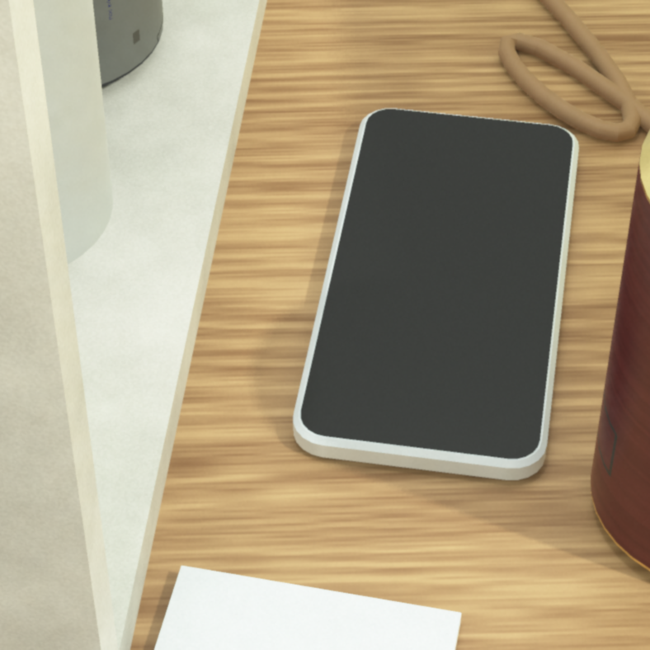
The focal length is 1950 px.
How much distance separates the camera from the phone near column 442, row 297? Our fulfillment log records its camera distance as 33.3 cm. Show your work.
Depth ~ 33.3 cm (from the question)
No estimate is needed, so the answer is 33.3 cm.
